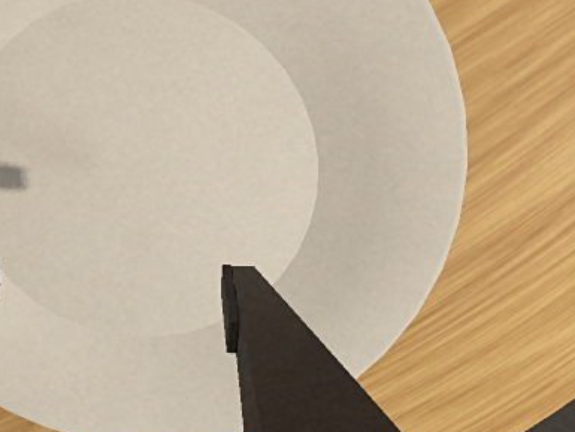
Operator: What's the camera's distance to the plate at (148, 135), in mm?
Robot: About 164 millimeters
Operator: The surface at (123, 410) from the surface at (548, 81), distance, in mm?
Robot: About 228 millimeters
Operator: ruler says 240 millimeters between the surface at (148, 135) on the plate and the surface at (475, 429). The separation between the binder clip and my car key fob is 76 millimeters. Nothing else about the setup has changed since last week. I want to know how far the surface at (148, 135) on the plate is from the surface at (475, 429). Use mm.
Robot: 240 millimeters
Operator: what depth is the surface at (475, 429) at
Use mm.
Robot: About 259 millimeters
